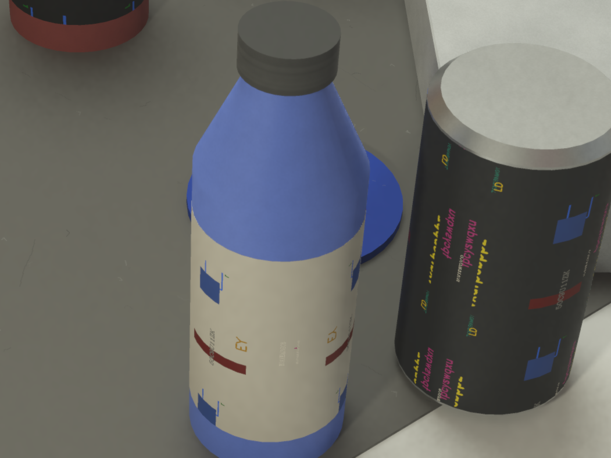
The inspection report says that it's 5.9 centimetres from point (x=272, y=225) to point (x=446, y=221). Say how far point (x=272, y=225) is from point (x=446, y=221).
5.9 centimetres.

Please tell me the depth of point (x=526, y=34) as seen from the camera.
55.5 centimetres.

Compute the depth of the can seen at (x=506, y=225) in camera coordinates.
41.1 centimetres.

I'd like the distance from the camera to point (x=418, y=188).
43.1 centimetres.

